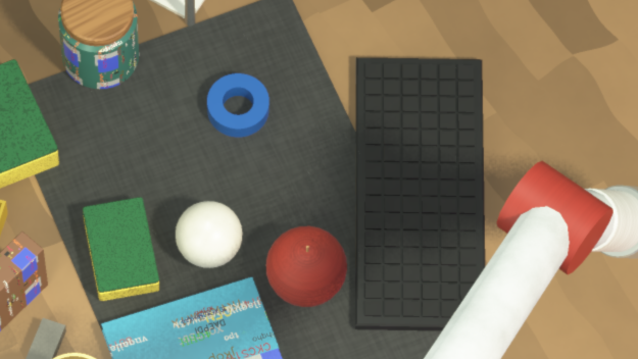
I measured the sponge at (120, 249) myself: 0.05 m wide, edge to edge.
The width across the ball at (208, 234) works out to 0.05 m.
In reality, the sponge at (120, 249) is 0.05 m wide.
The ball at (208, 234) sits 2.5 m from the camera.
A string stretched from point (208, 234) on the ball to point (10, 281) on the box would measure 0.16 m.
